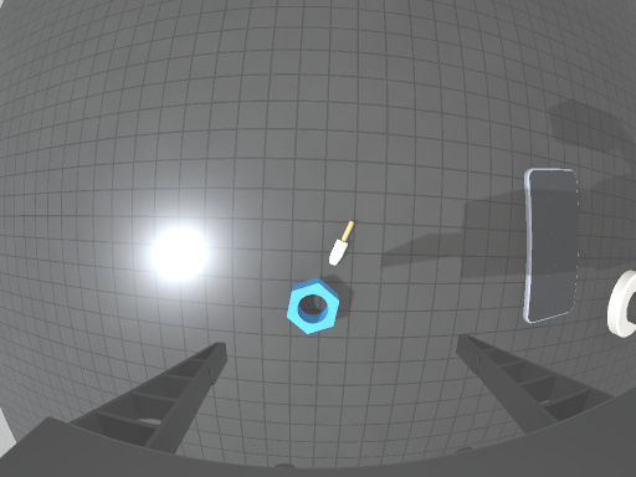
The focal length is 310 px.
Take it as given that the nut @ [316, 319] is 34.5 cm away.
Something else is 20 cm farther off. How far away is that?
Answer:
It works out to 54.5 cm.
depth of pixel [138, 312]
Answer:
36.2 cm.
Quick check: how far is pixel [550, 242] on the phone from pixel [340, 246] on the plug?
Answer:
Straight line: 29.6 cm.
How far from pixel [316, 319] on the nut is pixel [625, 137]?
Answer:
It comes to 61.9 cm.
